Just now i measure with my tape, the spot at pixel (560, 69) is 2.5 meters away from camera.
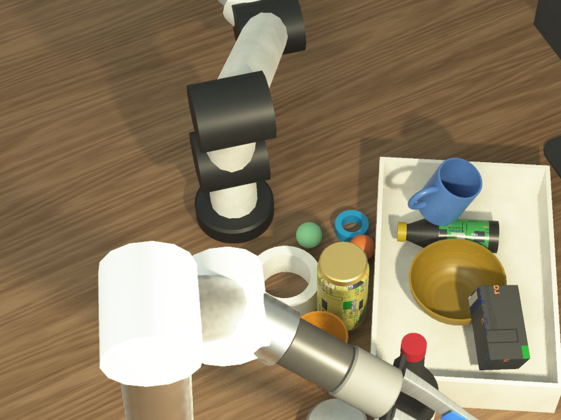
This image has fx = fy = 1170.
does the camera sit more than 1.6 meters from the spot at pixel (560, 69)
yes
